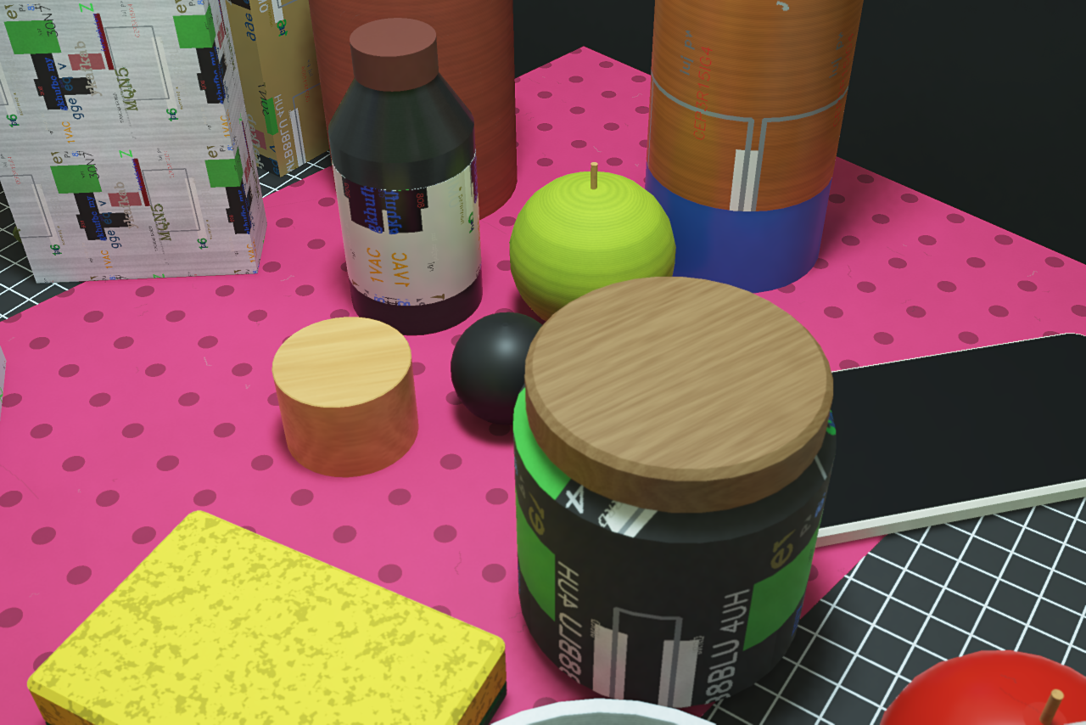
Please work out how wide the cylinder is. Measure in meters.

0.045

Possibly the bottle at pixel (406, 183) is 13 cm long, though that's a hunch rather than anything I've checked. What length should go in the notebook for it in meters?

0.119

